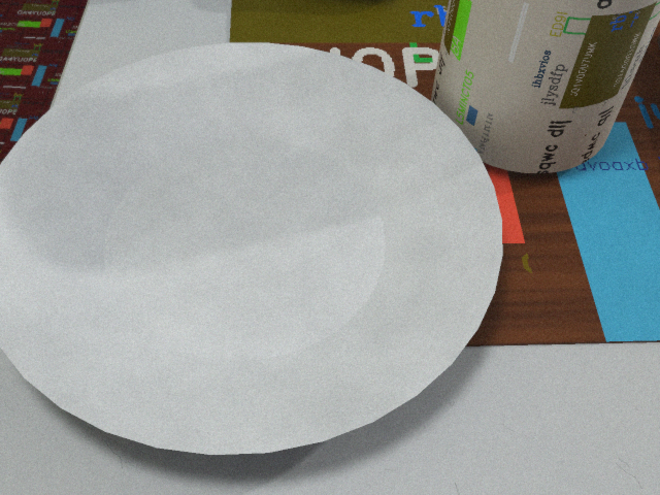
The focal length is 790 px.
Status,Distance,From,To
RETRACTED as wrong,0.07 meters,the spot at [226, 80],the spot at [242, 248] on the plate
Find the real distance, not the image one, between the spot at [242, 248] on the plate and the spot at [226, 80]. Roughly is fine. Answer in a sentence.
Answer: It's about 0.08 meters.
